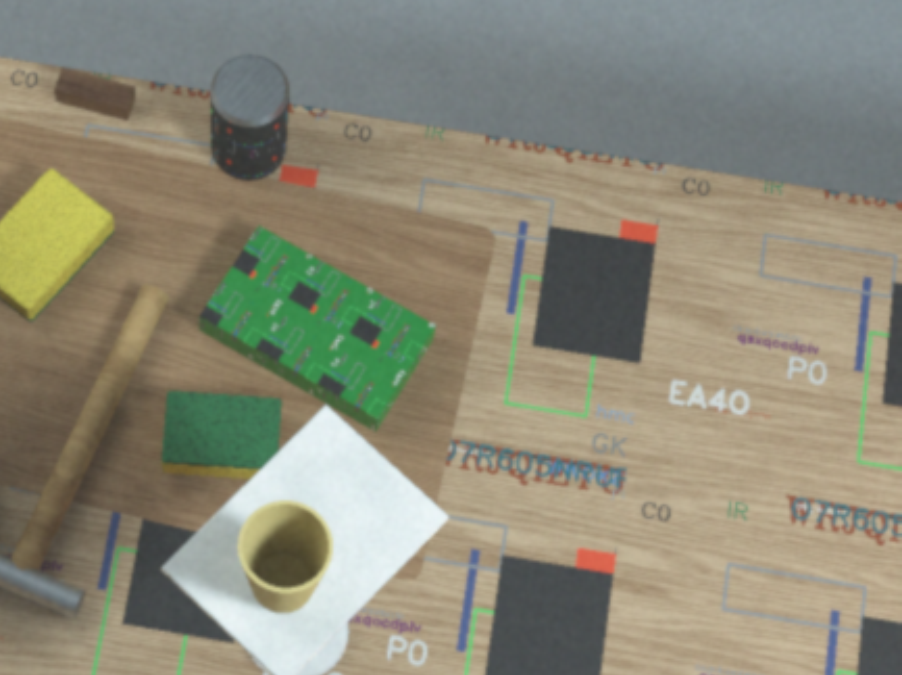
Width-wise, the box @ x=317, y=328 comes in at 10 cm.
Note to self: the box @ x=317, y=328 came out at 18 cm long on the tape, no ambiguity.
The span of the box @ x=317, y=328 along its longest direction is 18 cm.
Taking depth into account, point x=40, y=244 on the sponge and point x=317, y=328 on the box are 25 cm apart.
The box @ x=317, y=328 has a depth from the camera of 227 cm.
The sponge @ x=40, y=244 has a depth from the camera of 230 cm.
